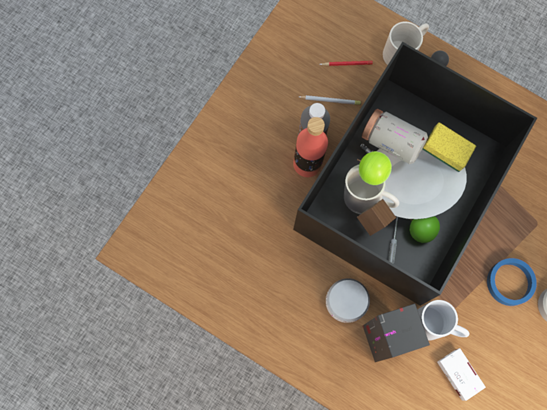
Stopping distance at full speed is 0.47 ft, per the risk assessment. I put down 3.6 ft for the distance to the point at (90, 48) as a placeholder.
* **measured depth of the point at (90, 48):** 8.4 ft
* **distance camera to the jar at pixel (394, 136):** 4.7 ft
